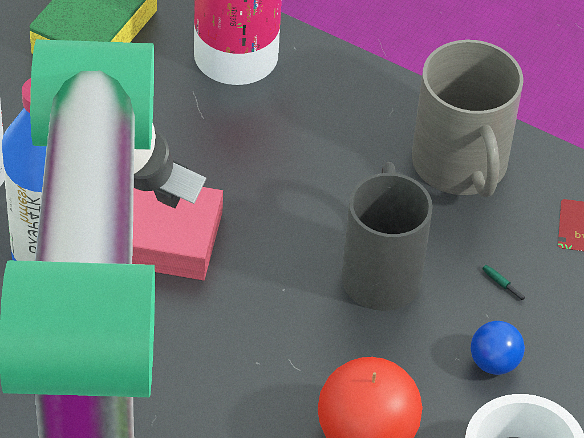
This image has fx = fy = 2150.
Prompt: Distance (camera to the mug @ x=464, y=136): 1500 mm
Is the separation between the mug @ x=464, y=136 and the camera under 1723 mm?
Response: Yes

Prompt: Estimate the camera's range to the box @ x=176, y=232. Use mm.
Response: 1482 mm.

